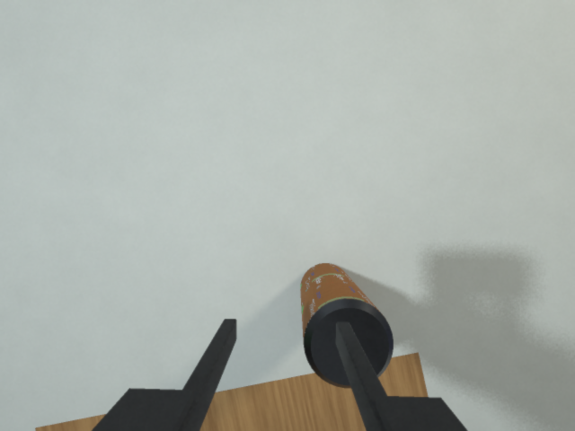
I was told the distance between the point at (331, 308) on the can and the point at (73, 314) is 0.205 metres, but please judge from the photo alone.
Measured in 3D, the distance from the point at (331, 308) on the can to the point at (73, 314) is 0.302 metres.
